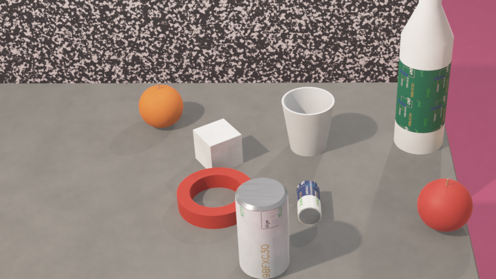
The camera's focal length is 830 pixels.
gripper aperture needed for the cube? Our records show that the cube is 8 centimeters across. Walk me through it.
True size = 8.0 cm, as given
So the width is 8.0 cm.
